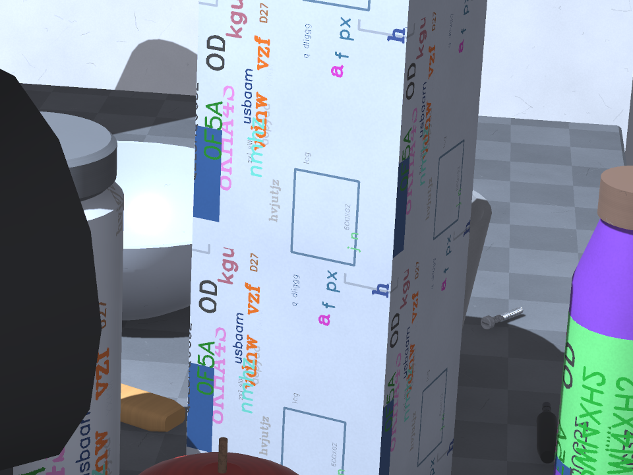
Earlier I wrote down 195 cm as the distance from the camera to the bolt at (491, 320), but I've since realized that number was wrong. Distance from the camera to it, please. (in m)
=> About 0.912 m.
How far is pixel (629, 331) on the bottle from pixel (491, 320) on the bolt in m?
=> The distance is about 0.191 m.
